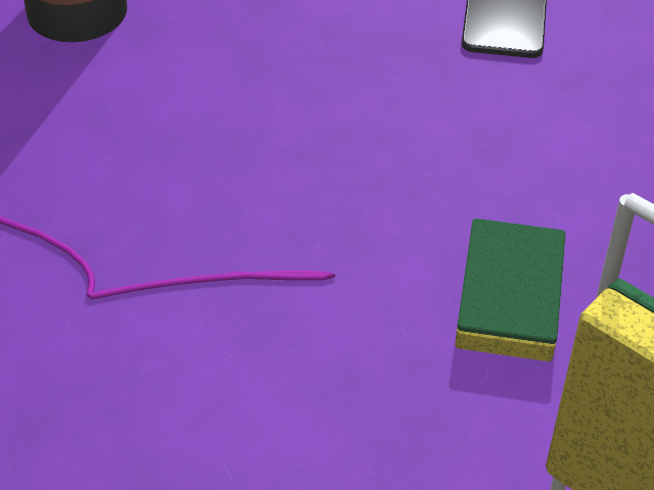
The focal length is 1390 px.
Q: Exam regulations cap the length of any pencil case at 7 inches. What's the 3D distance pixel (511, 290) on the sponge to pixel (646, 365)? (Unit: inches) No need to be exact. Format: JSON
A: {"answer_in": 18}
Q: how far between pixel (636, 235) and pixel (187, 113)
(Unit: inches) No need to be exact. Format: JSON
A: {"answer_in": 15}
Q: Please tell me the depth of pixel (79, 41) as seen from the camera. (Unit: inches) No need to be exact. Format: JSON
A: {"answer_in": 47}
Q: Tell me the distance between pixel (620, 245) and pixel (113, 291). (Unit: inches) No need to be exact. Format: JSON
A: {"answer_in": 21}
